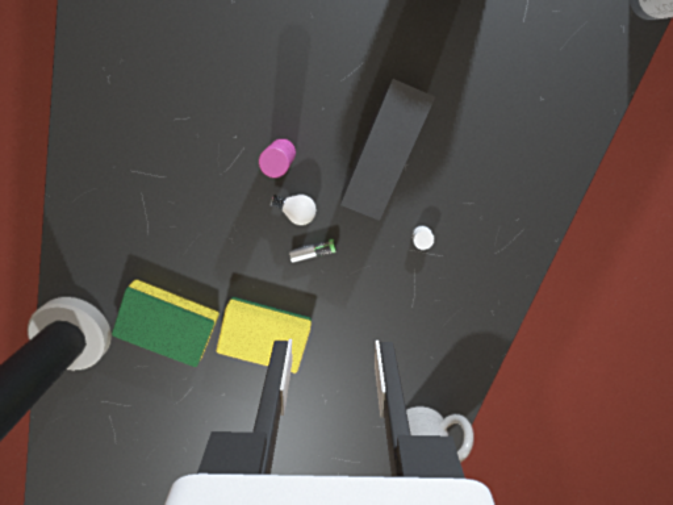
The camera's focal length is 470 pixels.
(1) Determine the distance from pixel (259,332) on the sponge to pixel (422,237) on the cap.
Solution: 8.3 inches
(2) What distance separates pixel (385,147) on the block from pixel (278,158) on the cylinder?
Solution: 3.9 inches
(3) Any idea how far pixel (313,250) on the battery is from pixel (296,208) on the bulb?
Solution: 2.2 inches
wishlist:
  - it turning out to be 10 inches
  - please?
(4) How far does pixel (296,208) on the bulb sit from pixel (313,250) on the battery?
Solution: 2.2 inches
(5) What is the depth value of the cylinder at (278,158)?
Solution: 17.1 inches
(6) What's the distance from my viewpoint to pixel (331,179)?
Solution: 19.7 inches
